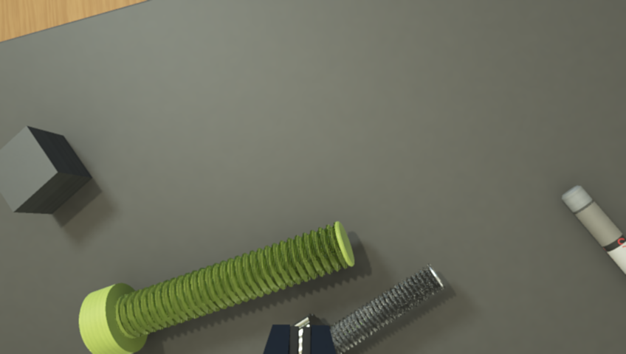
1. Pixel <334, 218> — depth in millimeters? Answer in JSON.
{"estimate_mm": 231}
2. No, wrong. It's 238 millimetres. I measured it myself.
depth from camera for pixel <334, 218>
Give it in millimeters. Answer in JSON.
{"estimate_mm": 238}
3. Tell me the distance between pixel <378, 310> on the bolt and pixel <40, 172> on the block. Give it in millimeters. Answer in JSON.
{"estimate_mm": 167}
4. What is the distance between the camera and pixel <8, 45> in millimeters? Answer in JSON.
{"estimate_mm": 287}
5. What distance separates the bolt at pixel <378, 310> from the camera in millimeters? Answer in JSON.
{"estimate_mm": 211}
